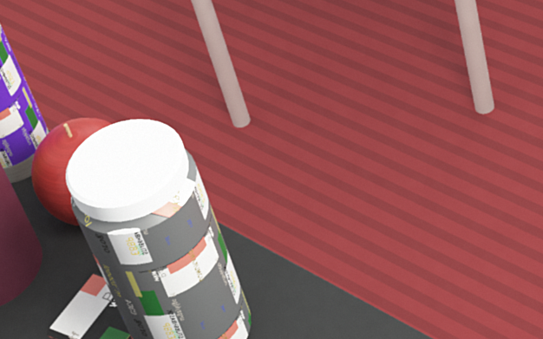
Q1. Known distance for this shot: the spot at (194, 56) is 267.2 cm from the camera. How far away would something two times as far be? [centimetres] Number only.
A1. 534.4

